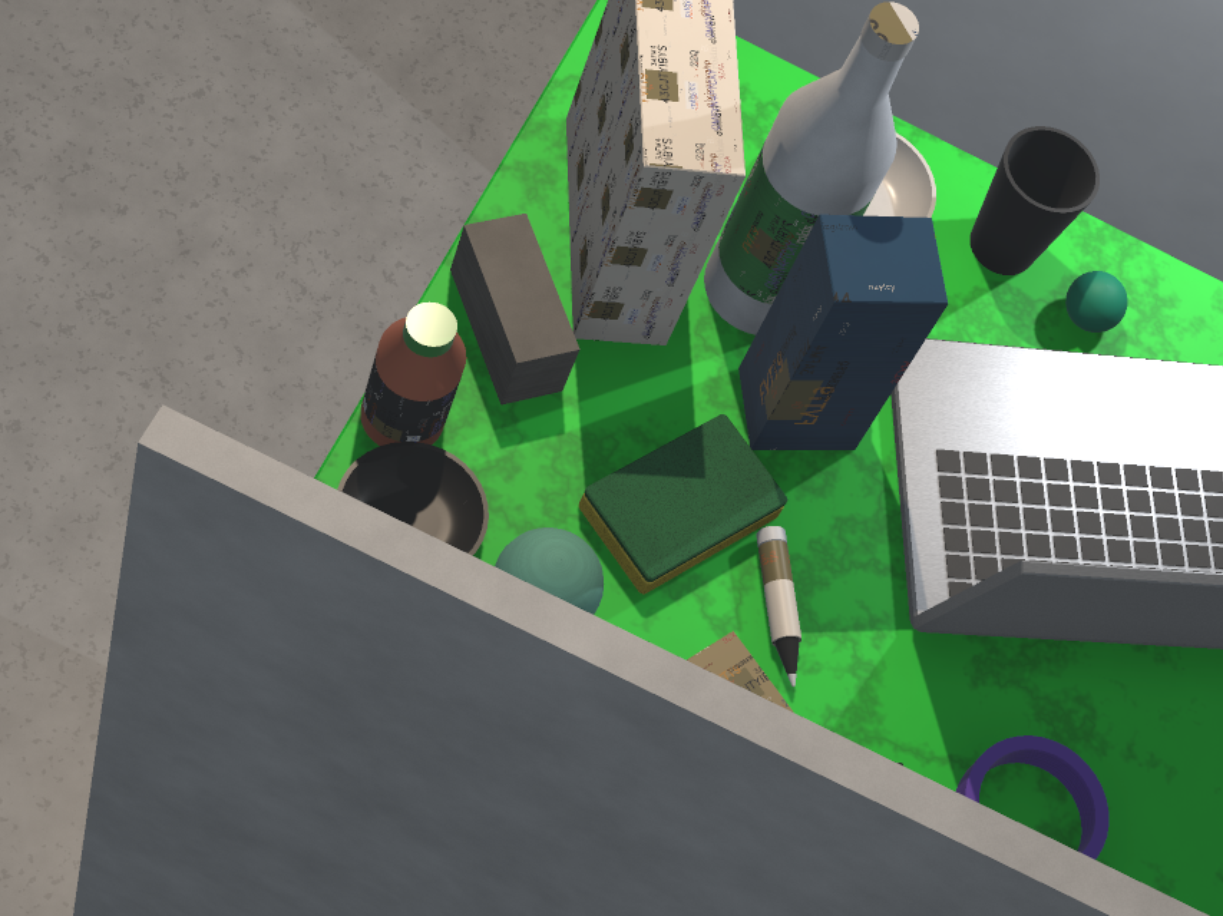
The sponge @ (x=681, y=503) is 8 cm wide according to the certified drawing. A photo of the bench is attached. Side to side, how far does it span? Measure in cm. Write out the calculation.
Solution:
True size ≈ 8.0 cm (given)
Answer: 8.0 cm
